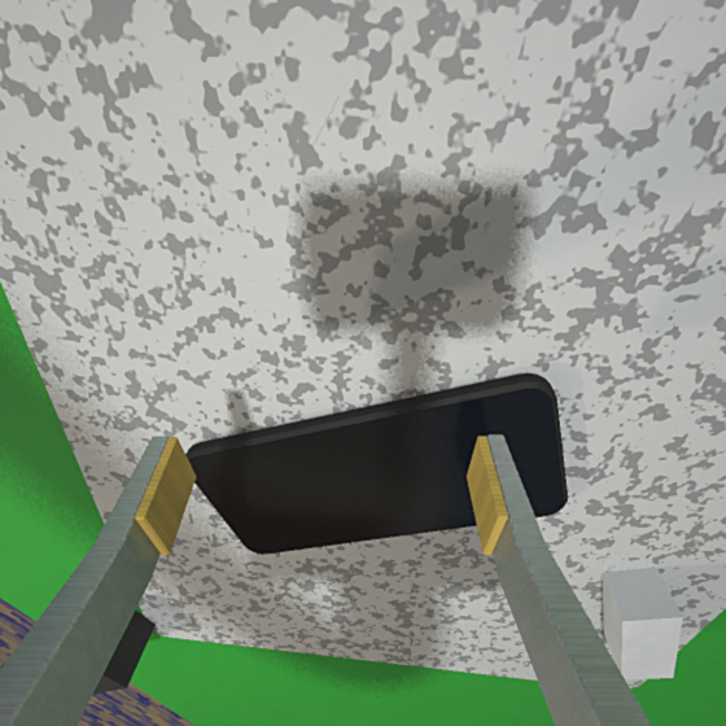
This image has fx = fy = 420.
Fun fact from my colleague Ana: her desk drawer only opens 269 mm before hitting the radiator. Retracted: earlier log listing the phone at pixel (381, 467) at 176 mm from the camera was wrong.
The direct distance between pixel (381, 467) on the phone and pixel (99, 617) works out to 107 mm.
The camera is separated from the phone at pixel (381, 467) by 174 mm.
